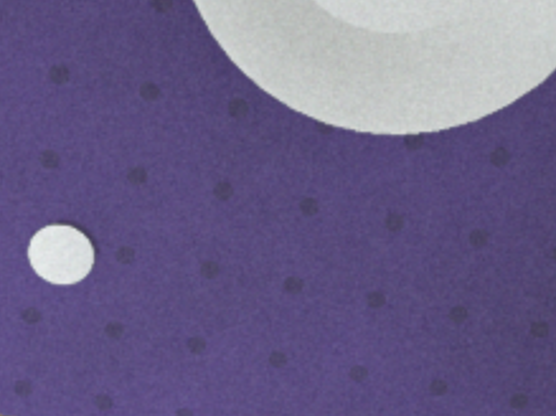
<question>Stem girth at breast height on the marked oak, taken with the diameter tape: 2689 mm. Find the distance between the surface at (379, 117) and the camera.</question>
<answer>Roughly 366 mm from the viewpoint.</answer>
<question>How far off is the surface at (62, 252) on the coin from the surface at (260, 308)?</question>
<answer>Roughly 82 mm.</answer>
